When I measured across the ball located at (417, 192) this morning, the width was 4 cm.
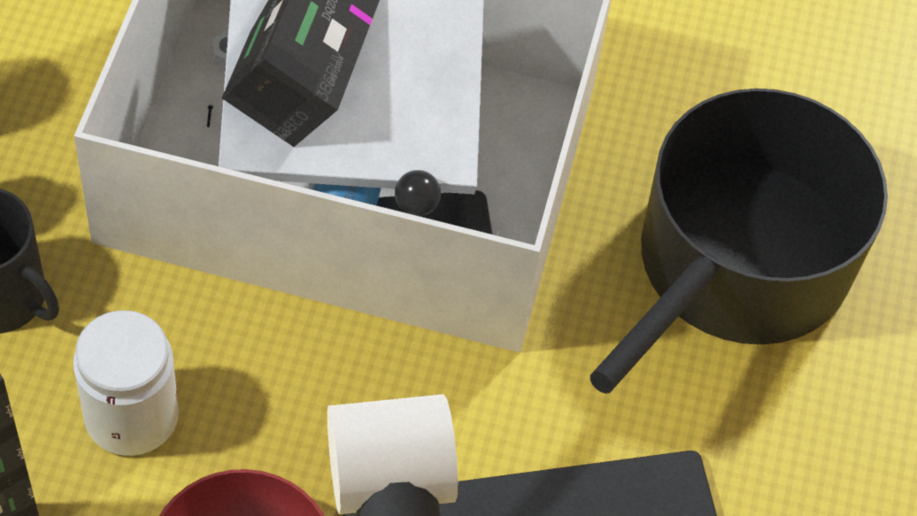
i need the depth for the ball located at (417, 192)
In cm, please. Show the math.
True span = 4.0 cm (your figure)
Edges: (395, 192), (440, 192)
Span in pixels = 440 − 395 = 45 px
Focal length ≈ 2080 px
Depth = focal length × true span / span in pixels = 2080 × 4.0 / 45 = 184.9 cm
